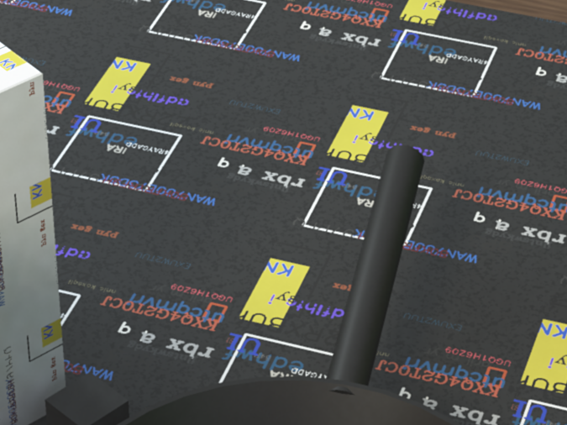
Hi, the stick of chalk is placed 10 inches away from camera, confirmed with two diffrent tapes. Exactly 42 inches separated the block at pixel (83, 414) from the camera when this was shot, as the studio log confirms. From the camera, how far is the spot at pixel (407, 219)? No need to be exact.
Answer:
About 45 inches.
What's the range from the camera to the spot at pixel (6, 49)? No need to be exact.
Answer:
About 39 inches.
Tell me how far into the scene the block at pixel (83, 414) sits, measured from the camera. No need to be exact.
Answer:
42 inches.
